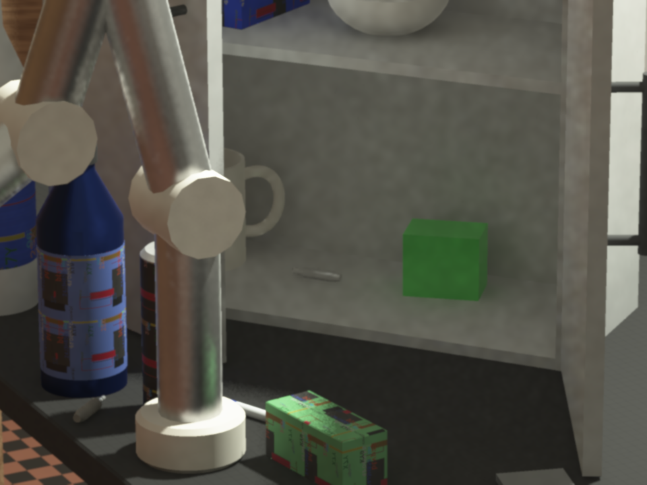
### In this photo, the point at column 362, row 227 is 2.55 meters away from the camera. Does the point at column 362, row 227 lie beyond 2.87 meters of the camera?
Nope.

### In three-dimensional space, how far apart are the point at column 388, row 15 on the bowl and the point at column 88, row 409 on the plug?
0.36 meters.

